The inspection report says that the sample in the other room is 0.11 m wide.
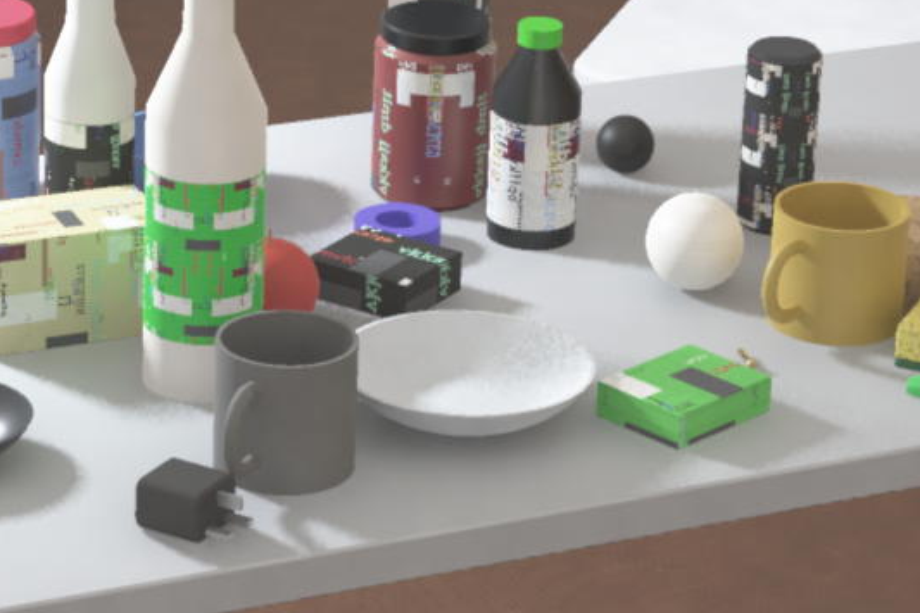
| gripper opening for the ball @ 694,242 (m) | 0.06 |
